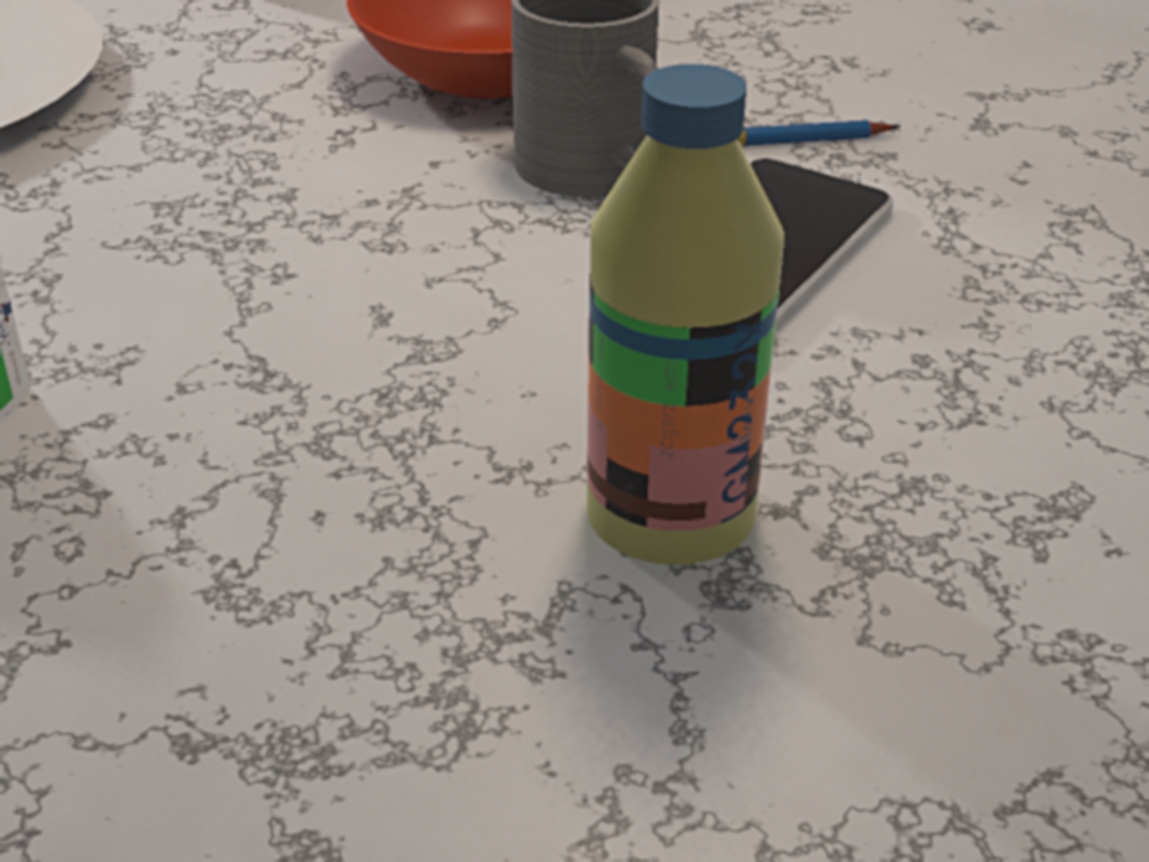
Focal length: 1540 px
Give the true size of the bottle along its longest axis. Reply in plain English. The overall length of the bottle works out to 16.4 centimeters.
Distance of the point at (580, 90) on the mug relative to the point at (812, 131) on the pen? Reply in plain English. As the crow flies, the point at (812, 131) on the pen to the point at (580, 90) on the mug is 13.6 centimeters.
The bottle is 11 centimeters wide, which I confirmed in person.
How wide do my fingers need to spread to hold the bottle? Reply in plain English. Measured across, the bottle comes to 11 centimeters.
